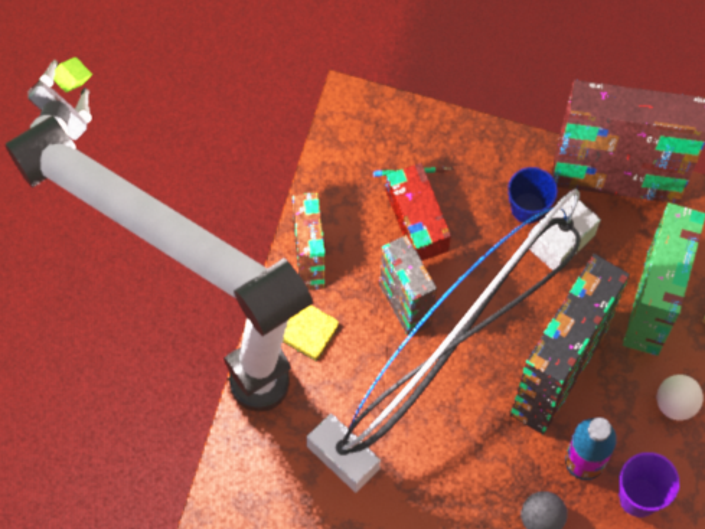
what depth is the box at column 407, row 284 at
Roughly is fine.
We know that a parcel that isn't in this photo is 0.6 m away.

It's about 3.1 m away.

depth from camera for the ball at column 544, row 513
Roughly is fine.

Roughly 3.1 m from the viewpoint.

